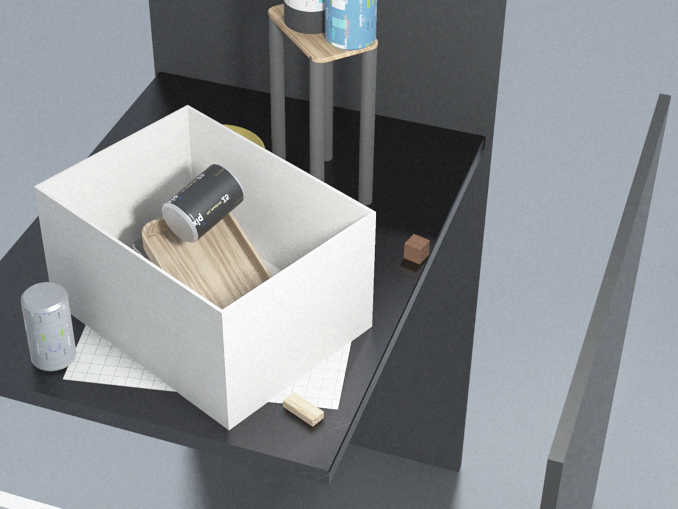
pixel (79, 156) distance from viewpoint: 4.01 meters
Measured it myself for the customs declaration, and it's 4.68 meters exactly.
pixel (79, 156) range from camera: 4.68 meters
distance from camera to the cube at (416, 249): 2.59 meters
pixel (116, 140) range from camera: 2.91 meters
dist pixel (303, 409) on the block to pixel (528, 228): 2.25 meters
